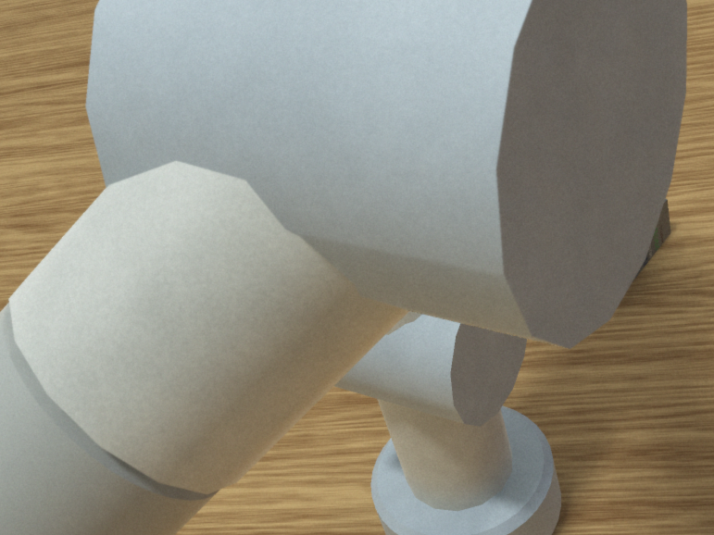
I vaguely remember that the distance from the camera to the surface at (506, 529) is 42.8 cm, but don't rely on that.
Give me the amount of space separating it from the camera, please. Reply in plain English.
It's 54.6 cm away.
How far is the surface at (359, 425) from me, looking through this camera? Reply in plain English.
Approximately 66.2 cm.
